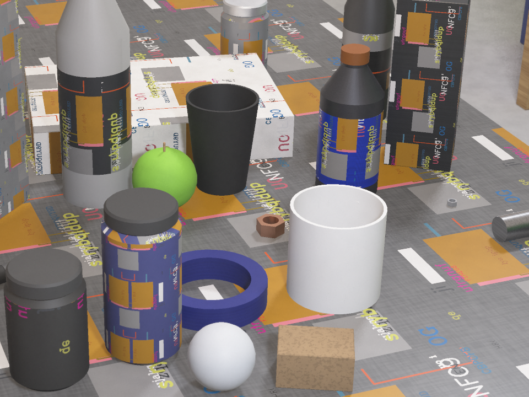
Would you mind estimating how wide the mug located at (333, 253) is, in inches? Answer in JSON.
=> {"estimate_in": 3.4}
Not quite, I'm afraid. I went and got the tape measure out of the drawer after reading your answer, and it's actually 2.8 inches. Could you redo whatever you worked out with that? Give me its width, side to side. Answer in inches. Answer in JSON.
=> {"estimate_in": 2.8}
